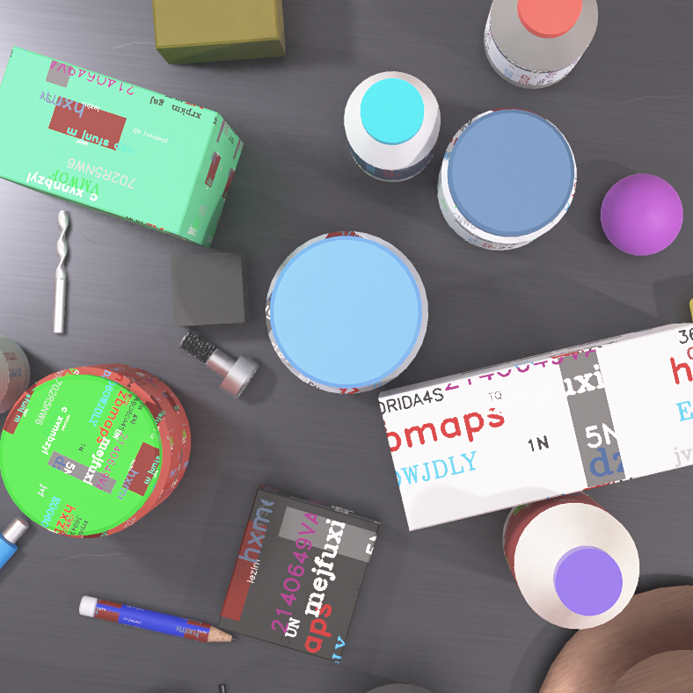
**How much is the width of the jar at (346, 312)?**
7.8 cm

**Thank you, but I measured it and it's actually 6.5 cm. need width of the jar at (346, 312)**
6.5 cm

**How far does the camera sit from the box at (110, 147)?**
74.8 cm

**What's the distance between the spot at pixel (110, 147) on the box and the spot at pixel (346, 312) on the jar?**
11.7 cm

